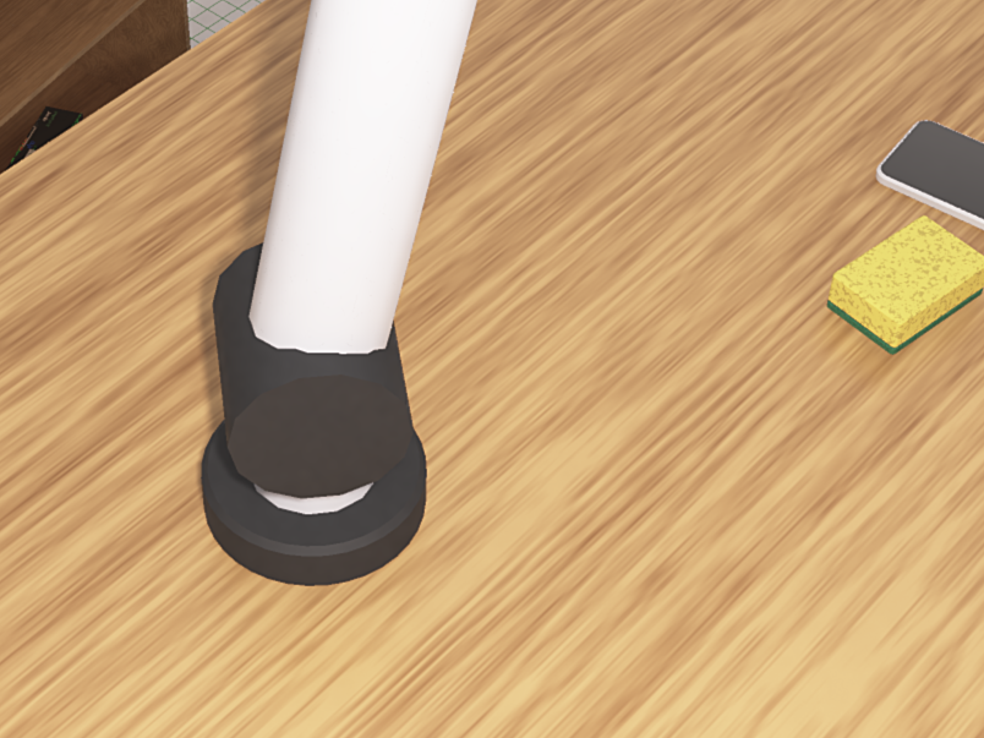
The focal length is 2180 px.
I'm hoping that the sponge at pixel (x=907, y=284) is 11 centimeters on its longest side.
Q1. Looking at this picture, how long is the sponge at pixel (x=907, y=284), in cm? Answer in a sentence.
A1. The span of the sponge at pixel (x=907, y=284) along its longest direction is 9 centimeters.

